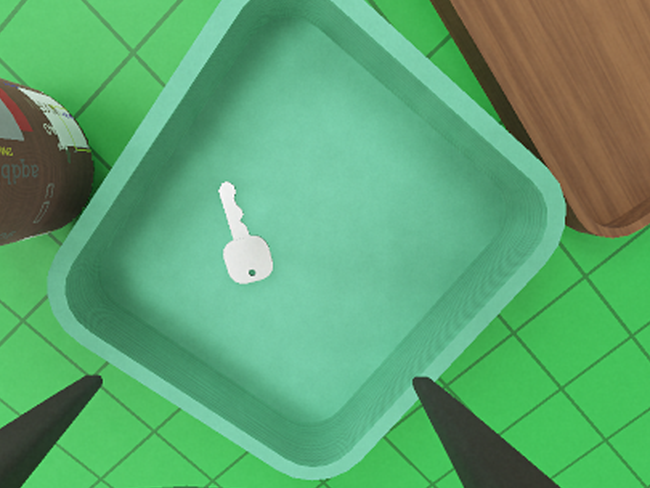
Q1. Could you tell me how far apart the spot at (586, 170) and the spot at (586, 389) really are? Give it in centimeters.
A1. 13.2 cm

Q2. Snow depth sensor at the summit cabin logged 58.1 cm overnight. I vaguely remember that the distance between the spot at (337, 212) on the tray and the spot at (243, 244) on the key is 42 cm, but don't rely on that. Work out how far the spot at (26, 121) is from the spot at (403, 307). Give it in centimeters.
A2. 19.7 cm

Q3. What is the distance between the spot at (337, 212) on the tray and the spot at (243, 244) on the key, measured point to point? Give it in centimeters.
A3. 5.3 cm

